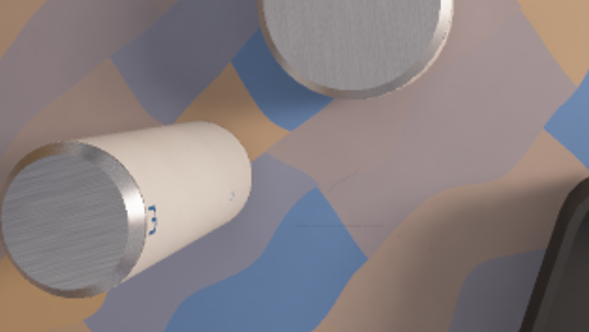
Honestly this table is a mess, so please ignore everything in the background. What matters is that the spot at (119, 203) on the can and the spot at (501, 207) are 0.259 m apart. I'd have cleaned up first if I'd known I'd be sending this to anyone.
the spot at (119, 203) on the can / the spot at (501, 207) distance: 0.259 m.
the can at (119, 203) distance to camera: 0.376 m.
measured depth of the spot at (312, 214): 0.55 m.
